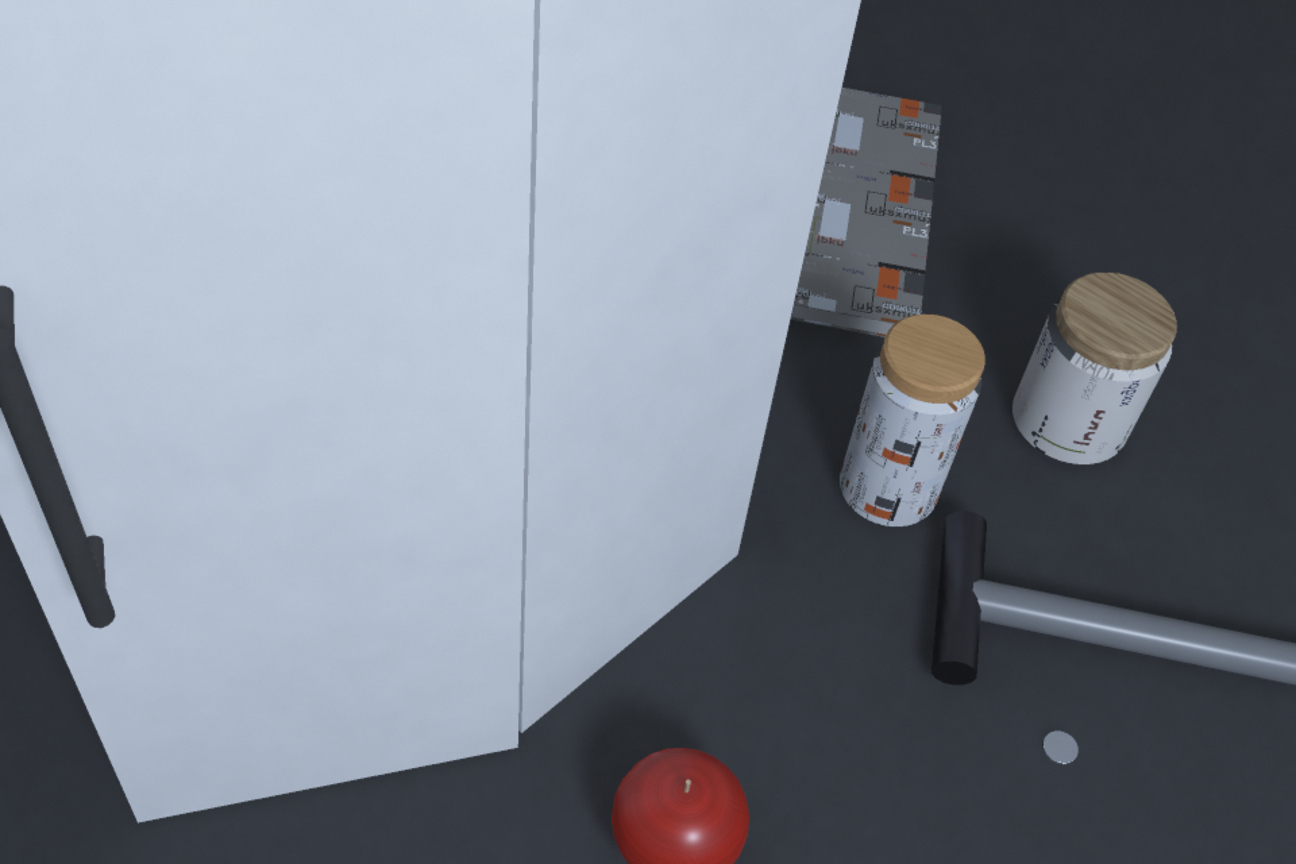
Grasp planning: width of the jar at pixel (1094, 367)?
7.6 centimeters

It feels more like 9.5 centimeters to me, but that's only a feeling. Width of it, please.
7.6 centimeters

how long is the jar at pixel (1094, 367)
12.6 centimeters

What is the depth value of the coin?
89.5 centimeters

